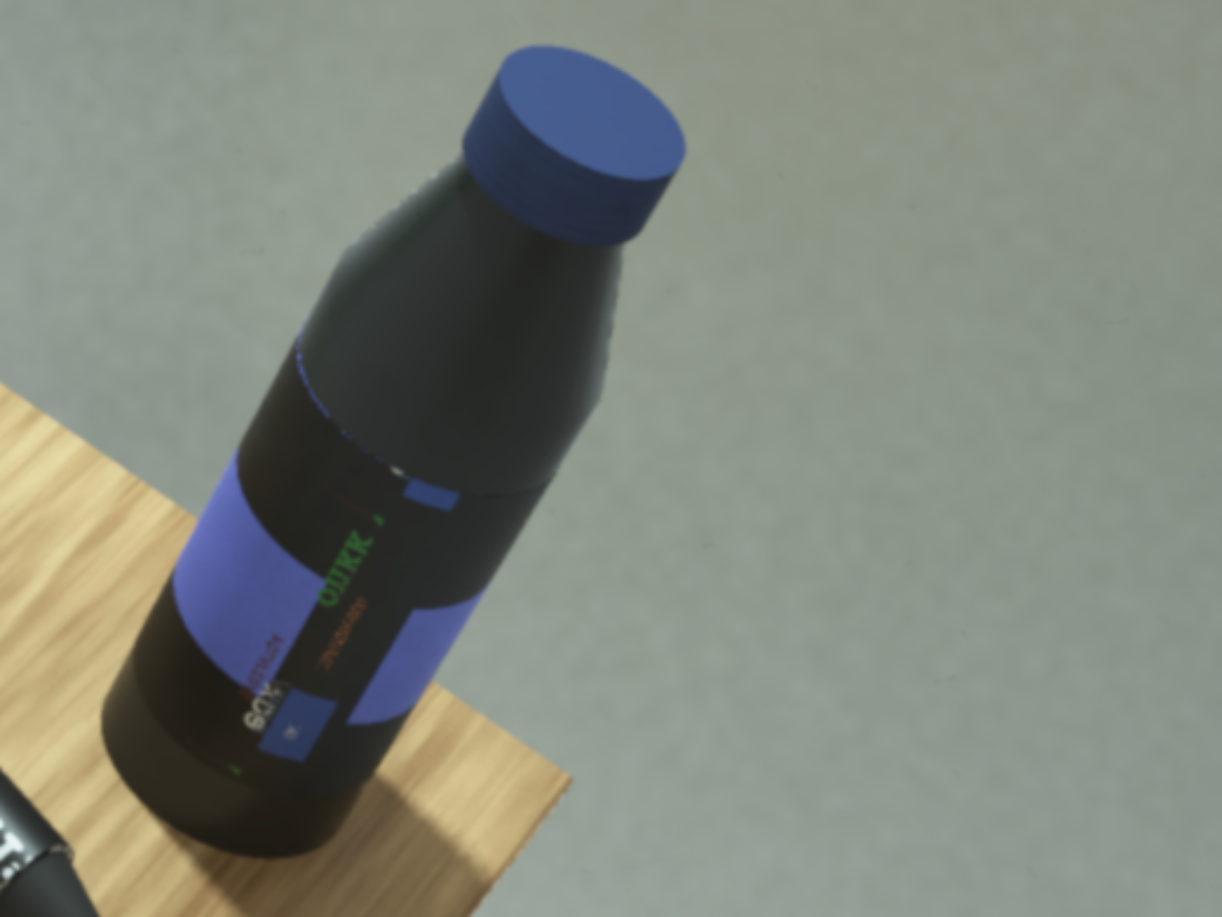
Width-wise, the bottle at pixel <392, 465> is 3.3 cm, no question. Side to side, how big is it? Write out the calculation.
Actual span ≈ 3.3 cm, as given
So the width is 3.3 cm.
